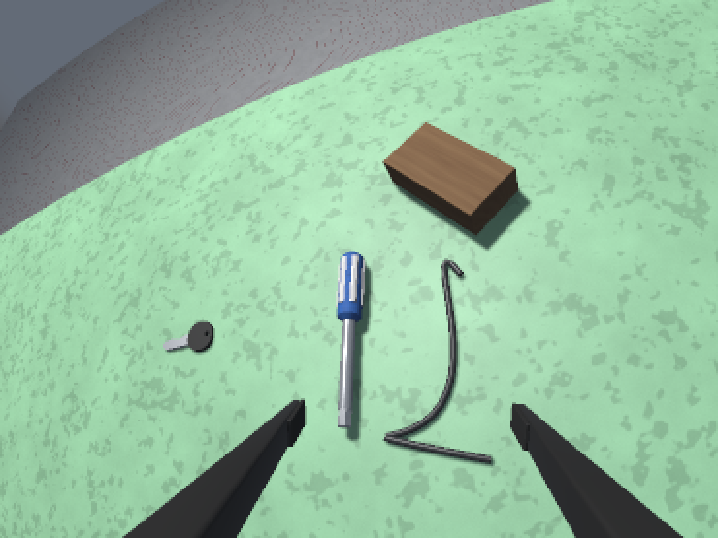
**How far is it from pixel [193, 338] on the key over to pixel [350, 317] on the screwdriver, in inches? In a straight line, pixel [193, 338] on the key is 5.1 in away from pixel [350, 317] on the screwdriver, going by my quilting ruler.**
5.1

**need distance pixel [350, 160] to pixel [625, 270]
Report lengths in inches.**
8.8

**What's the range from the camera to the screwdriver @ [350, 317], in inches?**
11.1

